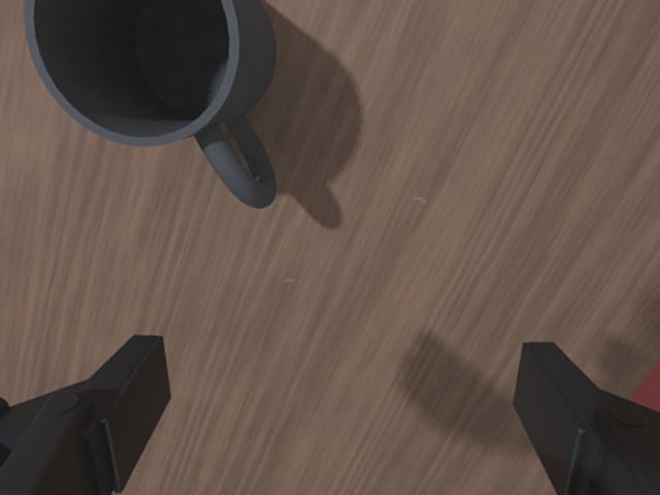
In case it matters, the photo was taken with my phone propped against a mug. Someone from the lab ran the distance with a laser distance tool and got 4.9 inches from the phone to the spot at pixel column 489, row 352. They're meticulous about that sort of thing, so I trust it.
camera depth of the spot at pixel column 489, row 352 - 4.9 inches.
